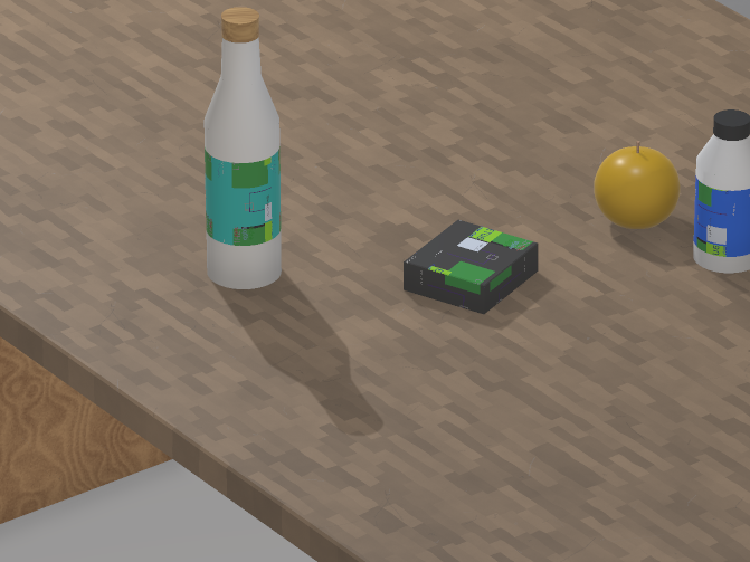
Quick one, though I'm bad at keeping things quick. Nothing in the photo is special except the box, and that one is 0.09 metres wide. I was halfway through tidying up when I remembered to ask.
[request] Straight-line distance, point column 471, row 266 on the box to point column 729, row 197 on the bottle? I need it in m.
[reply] 0.22
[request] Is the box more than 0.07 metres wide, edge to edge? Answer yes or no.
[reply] Yes.
